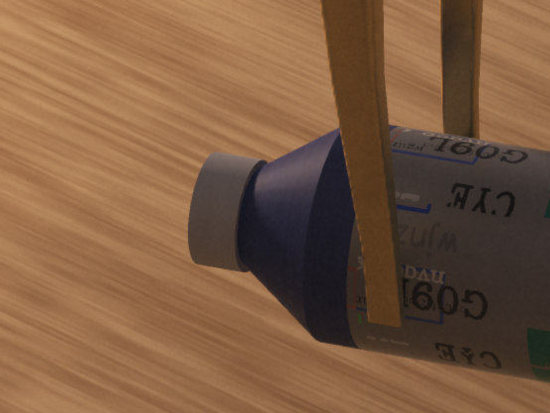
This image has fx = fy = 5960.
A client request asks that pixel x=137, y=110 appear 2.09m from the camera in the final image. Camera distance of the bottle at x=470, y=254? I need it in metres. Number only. 1.52
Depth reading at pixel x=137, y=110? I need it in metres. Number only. 2.15
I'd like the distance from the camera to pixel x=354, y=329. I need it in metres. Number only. 1.54
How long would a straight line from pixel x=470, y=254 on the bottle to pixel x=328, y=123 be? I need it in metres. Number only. 0.63
